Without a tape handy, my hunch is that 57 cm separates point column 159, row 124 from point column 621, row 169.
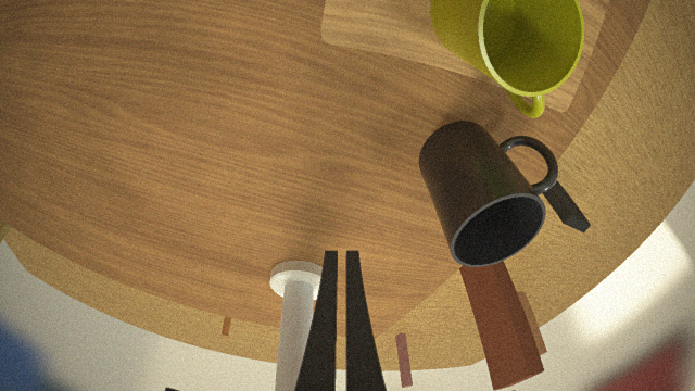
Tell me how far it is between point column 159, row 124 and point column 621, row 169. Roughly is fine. Just about 260 cm.
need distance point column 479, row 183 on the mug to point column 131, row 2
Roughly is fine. Approximately 33 cm.
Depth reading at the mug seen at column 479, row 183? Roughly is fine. That's 18 cm.
